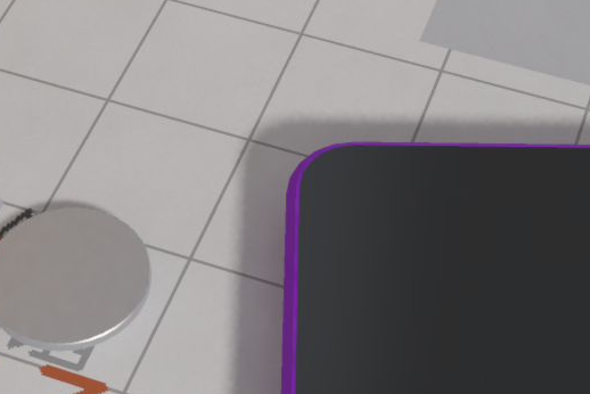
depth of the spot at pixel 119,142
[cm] Approximately 24cm
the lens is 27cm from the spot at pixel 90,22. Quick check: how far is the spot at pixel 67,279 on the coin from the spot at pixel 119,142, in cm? Approximately 3cm
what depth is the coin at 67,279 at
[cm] Approximately 23cm
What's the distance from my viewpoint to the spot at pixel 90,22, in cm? 27cm
